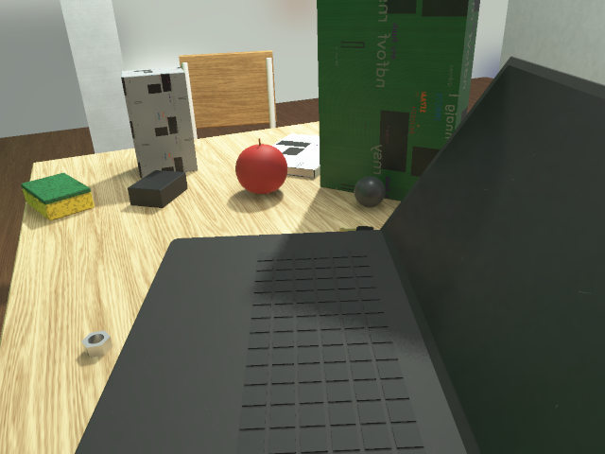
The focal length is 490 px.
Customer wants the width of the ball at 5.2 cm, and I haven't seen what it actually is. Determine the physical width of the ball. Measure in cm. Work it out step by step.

Depth ≈ 61.3 cm
Edges: (354, 191), (385, 191)
Apparent size = 385 - 354 = 31 px
True size = depth * apparent size / focal length = 61.3 * 31 / 490 = 3.9 cm
